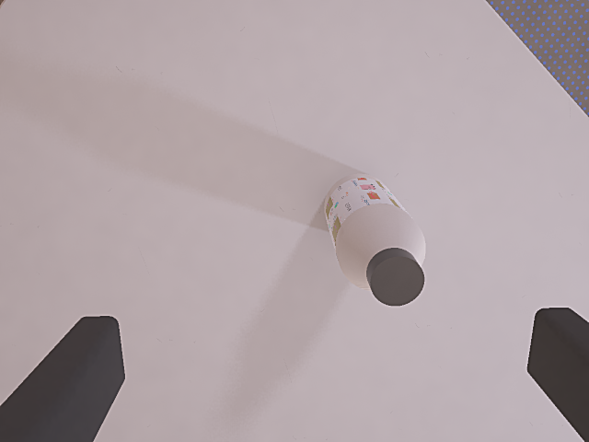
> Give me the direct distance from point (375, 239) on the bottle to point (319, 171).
Just about 12.2 centimetres.
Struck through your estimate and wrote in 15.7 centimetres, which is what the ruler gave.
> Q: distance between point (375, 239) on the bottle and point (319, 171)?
Straight line: 15.7 centimetres.
